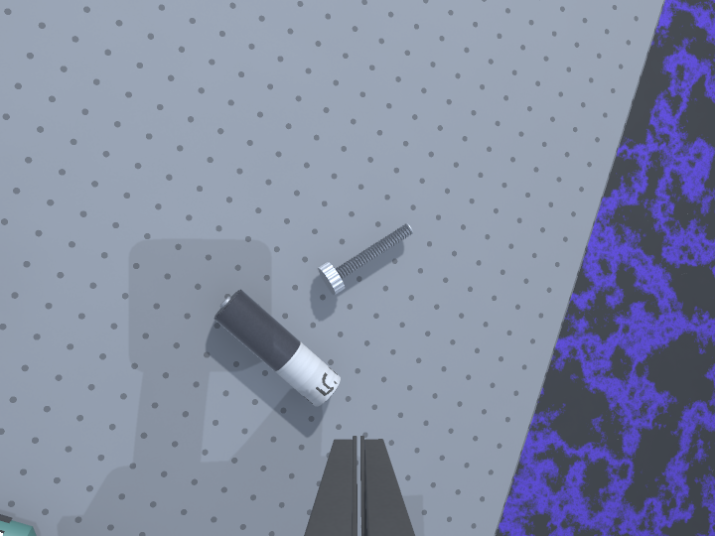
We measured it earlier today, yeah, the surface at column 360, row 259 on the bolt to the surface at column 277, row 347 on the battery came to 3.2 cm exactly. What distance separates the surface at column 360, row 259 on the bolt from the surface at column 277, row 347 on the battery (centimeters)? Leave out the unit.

3.2

